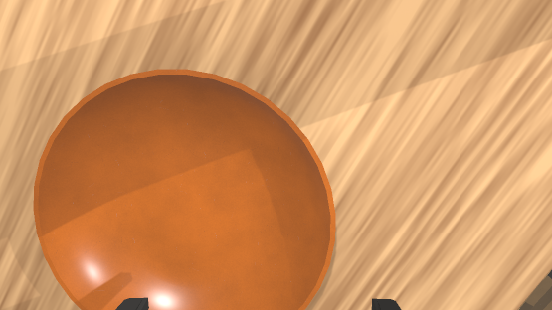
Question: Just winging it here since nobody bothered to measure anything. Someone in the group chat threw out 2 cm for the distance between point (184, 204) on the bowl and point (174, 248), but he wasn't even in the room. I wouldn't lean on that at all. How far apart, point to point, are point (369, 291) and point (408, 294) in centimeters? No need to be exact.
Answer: I'd say 3 cm.

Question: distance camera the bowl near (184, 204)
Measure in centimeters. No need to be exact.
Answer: The bowl near (184, 204) sits about 28 cm away.

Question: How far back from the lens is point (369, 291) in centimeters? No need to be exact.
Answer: Depth: 29 cm.

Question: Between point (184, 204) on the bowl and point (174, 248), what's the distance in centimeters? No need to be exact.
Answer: About 3 cm apart.

